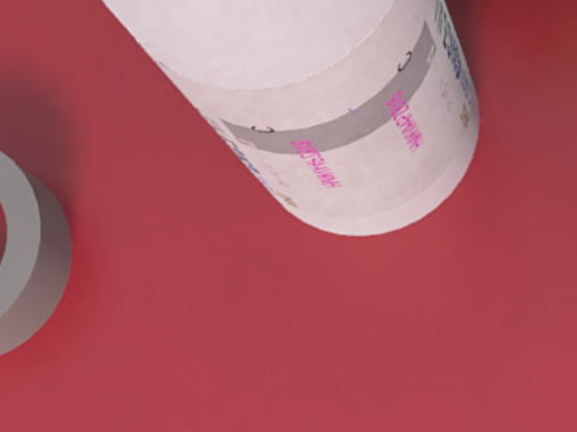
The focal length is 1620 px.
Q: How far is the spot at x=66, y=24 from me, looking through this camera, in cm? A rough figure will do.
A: approx. 38 cm
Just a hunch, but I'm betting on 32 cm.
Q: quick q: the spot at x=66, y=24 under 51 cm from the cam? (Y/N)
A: Y
